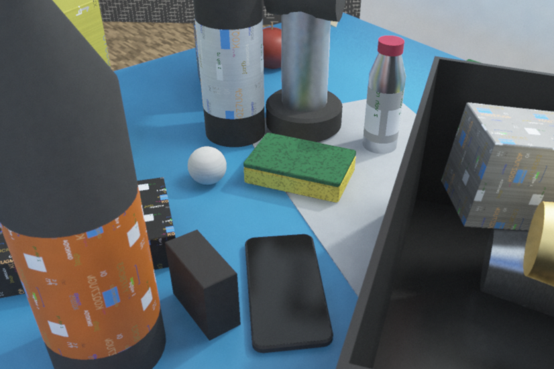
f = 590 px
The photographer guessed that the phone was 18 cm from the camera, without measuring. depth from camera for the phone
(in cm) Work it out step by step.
Physical size: about 6.7 cm
Opposite edges: (249, 295), (323, 290)
Size in pixels = sqrt((323 - 249)^2 + (295 - 290)^2) = 74 px
Distance = focal length * physical size / size in pixels = 590 * 6.7 / 74 = 53.4 cm
